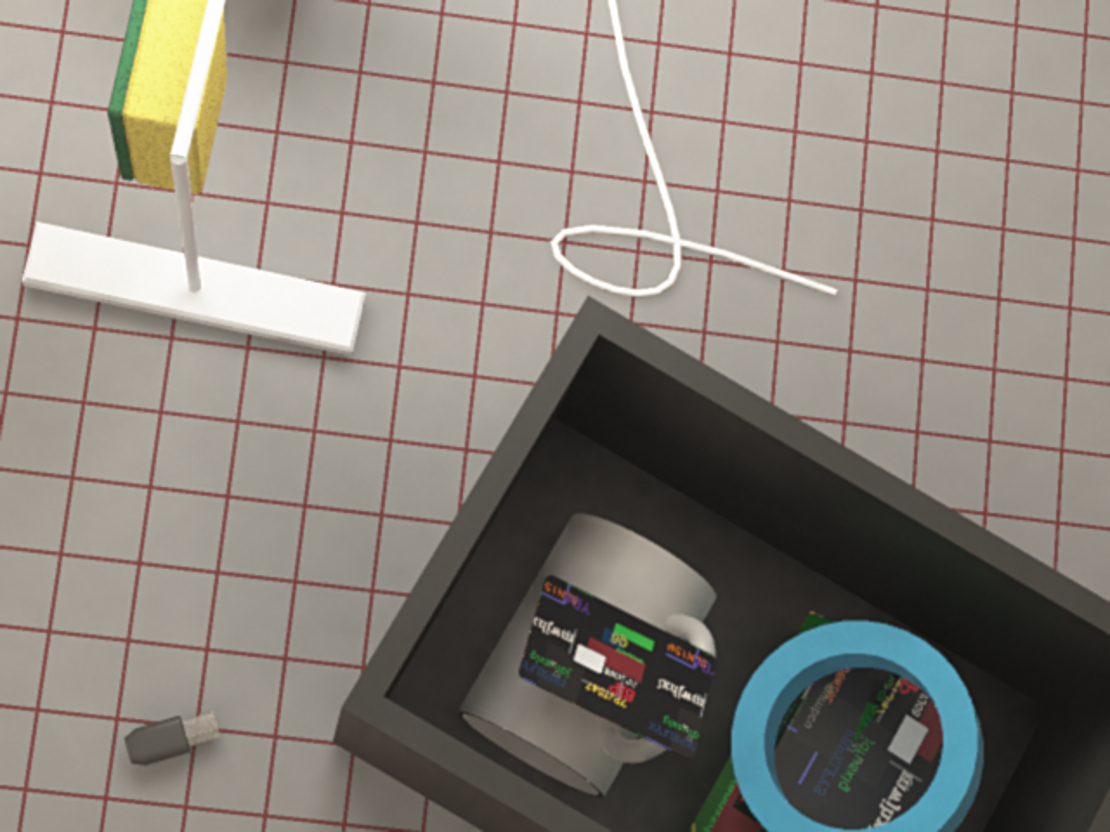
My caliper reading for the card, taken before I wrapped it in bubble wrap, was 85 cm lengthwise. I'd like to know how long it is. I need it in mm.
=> That 85 cm doesn't fit this picture. I'd estimate 85 mm.
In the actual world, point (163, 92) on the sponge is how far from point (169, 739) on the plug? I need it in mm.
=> 308 mm
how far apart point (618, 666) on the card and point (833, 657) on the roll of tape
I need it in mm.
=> 92 mm
